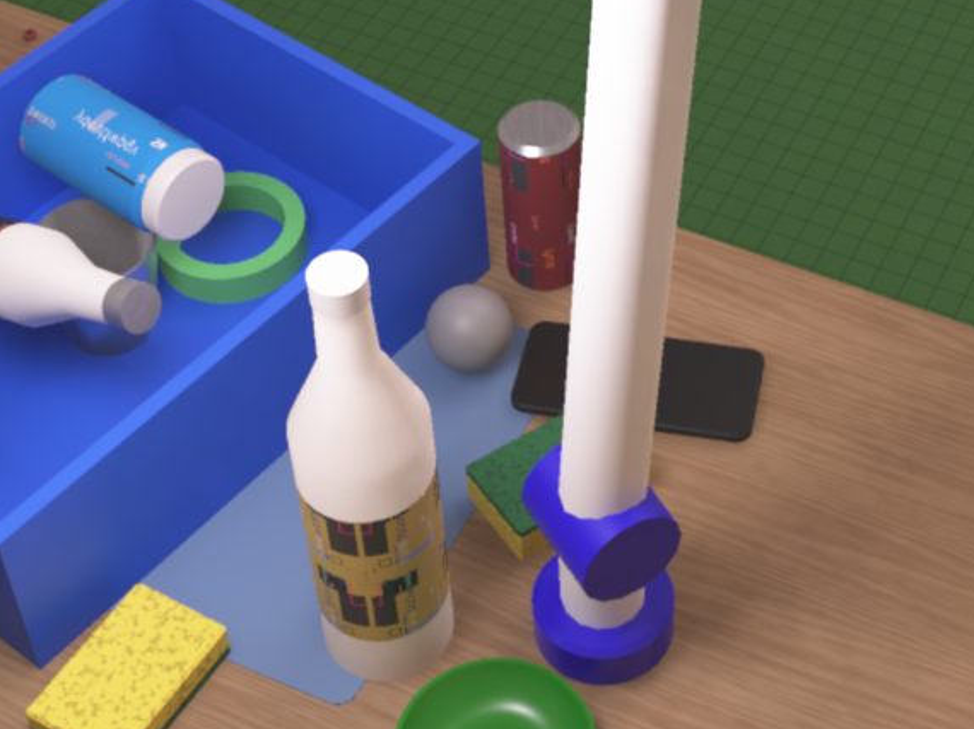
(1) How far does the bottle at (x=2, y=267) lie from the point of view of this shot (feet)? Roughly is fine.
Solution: 4 feet.
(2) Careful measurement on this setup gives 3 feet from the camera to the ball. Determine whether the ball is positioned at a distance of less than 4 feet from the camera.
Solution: Yes.
